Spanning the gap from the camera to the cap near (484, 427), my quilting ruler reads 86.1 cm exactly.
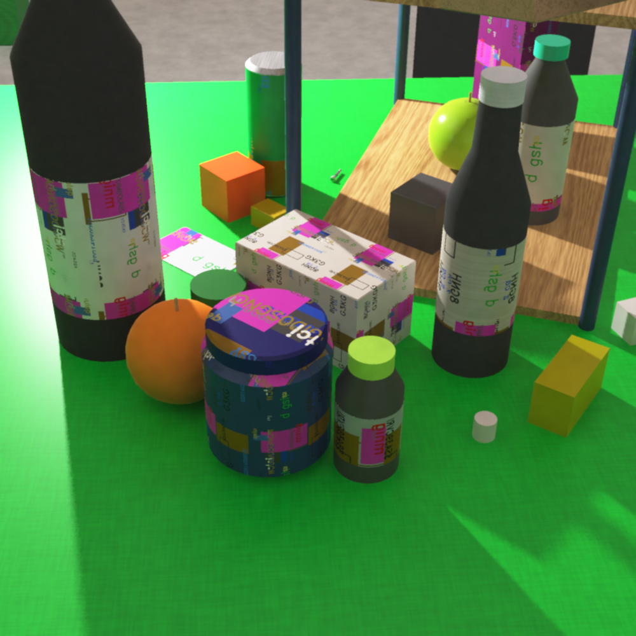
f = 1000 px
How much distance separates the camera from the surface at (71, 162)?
83.7 cm
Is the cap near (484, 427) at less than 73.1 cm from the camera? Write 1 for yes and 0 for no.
0
